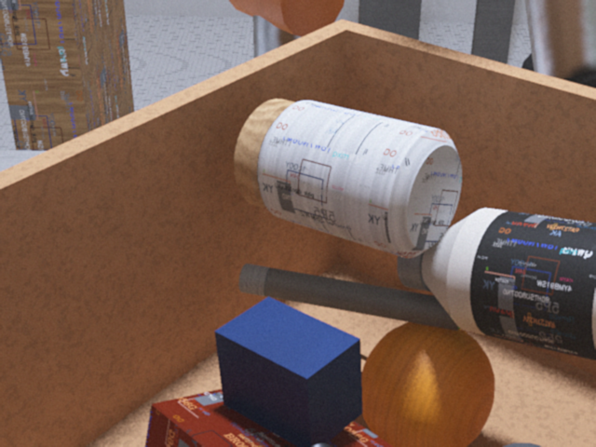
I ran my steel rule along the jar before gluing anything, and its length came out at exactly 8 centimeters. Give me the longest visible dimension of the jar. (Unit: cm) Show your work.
Physical size ≈ 8.0 cm (as stated)
So the length is 8.0 cm.
